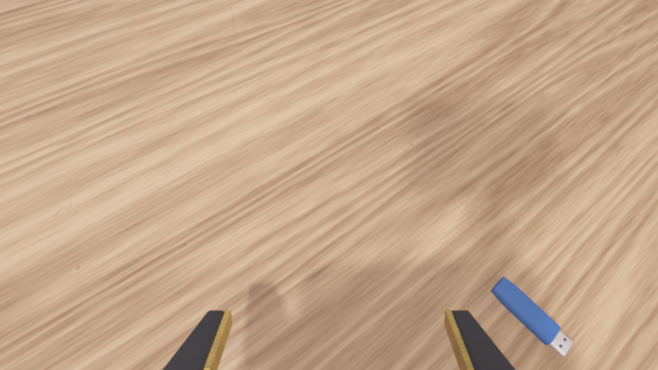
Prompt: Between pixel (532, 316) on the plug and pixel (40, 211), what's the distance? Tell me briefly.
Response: About 18.8 centimetres, straight-line.

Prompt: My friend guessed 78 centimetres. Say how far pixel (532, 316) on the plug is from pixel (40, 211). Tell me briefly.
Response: Around 18.8 centimetres.

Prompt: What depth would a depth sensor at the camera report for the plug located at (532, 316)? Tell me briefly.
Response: I'd estimate 19.5 centimetres.

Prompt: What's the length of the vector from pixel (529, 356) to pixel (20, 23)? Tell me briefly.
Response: Close to 25.3 centimetres.

